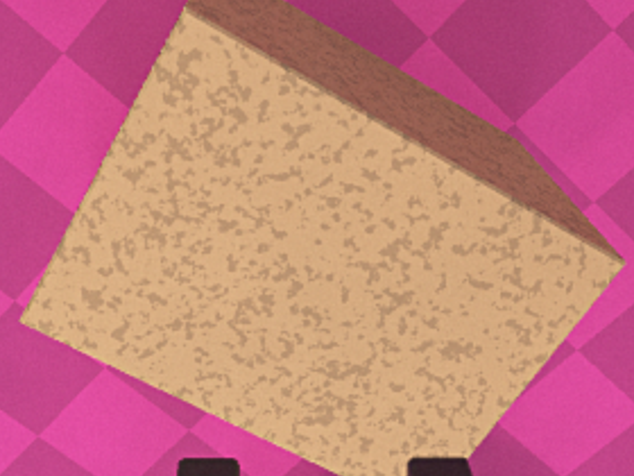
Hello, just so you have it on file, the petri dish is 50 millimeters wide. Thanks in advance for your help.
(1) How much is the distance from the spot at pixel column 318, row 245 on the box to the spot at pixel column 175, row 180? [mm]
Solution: 34 millimeters
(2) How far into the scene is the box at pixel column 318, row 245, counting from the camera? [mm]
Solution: 196 millimeters
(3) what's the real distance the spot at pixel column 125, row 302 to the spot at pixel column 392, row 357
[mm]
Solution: 62 millimeters
